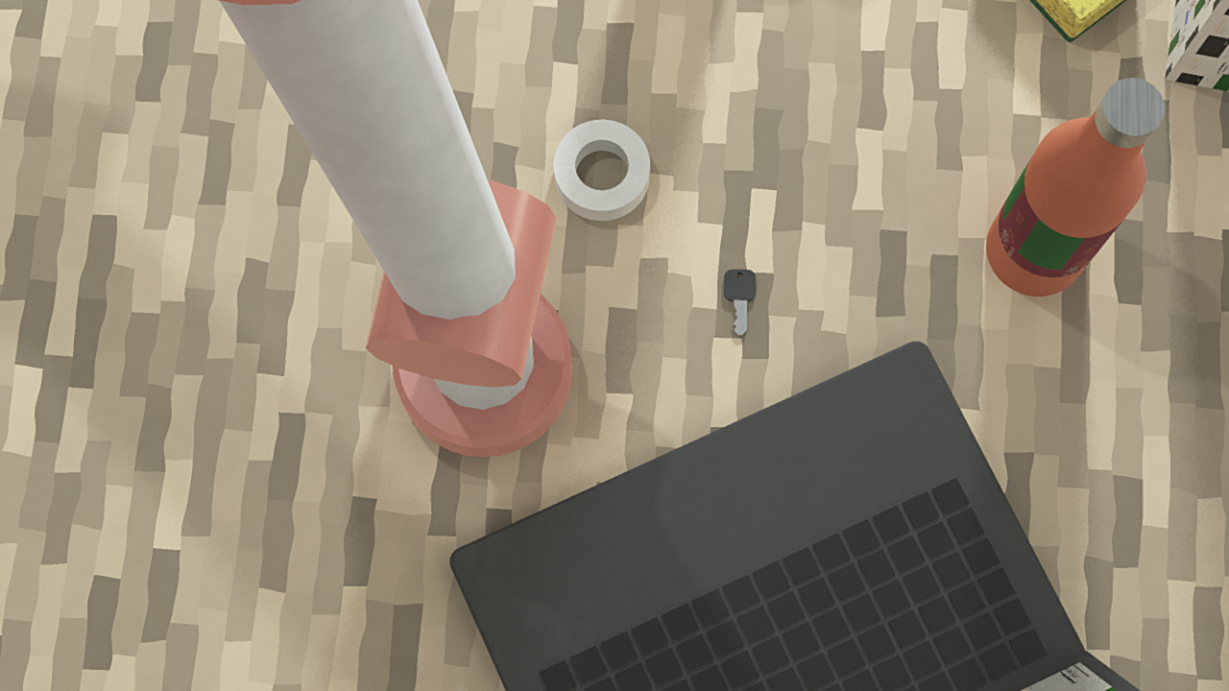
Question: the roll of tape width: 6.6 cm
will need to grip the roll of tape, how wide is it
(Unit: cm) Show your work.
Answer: Actual size = 6.6 cm (as stated)
There's nothing to calculate: the width is 6.6 cm.
